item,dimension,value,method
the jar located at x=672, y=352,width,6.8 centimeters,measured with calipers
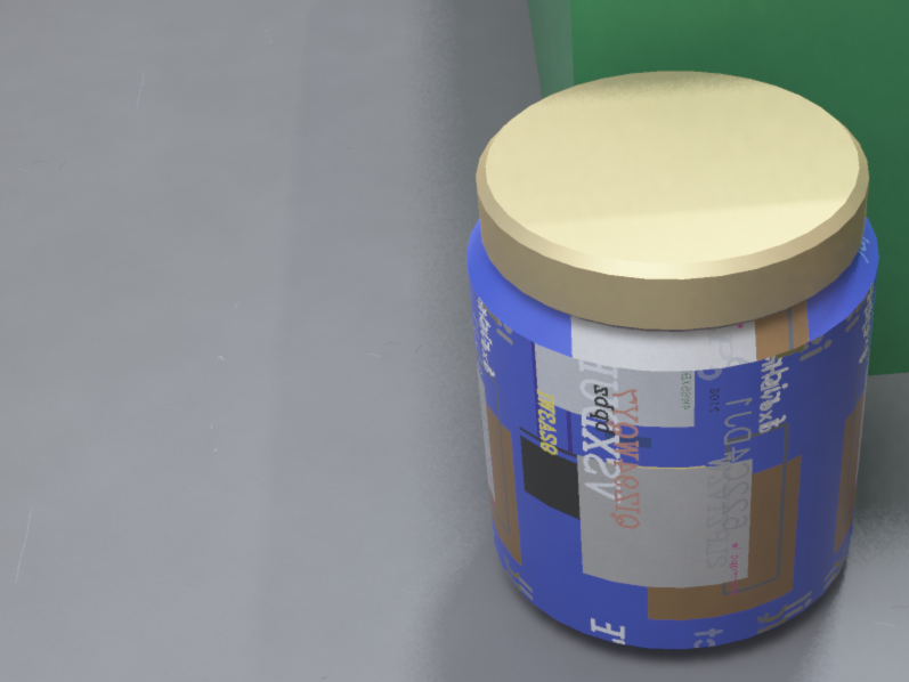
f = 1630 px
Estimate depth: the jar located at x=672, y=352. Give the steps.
Actual span = 6.8 cm (from the question)
Opposite edges: (478, 378), (871, 340)
Span in the image = √((871 - 478)² + (378 - 340)²) = 395 px
Depth = focal length × actual span / span in the image = 1630 × 6.8 / 395 = 28.1 cm
